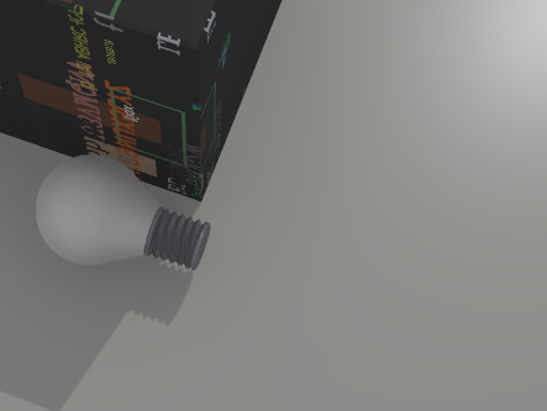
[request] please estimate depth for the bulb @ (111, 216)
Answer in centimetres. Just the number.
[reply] 27.6
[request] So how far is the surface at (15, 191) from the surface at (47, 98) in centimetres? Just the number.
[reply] 3.5
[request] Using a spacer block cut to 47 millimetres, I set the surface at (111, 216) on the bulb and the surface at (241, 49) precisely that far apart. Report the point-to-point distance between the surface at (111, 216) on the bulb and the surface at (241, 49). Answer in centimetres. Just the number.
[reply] 4.7
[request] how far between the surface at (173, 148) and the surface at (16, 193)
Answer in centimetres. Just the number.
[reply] 4.7
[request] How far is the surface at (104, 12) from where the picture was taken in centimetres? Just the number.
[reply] 23
